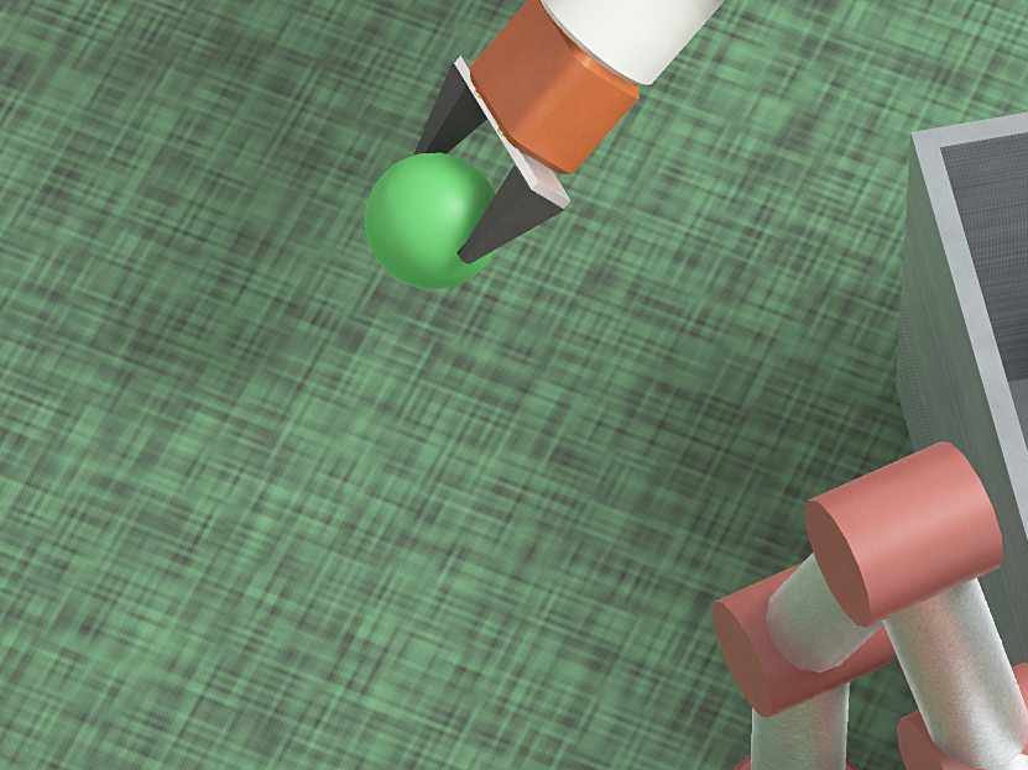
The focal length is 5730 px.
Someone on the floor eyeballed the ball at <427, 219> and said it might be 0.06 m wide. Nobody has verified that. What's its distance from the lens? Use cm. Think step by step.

Real span ≈ 5.6 cm
Edge pixels: (365, 221), (479, 221)
Apparent span = 479 − 365 = 114 px
Depth = focal length × real span / apparent span = 5730 × 5.6 / 114 = 281.5 cm
